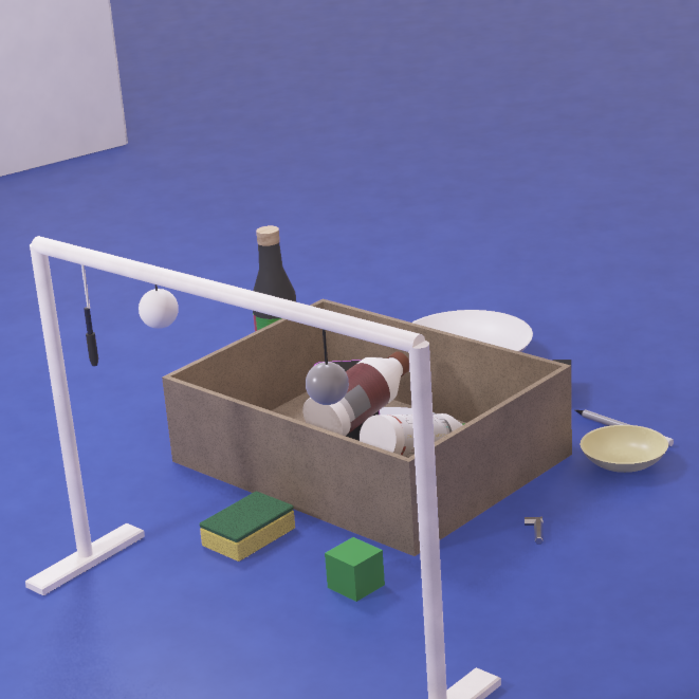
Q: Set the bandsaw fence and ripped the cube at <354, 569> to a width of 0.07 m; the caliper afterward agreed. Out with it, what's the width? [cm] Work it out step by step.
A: Physical span ≈ 7.0 cm, as given
So the width is 7.0 cm.
